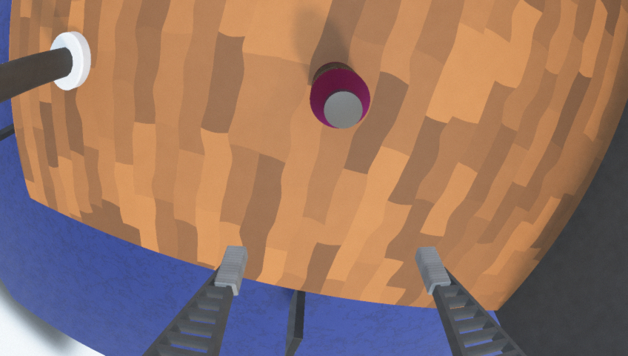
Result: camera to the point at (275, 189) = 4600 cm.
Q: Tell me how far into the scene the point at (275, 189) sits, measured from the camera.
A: Roughly 39.4 cm. The 4600 cm figure must have the wrong number or unit.
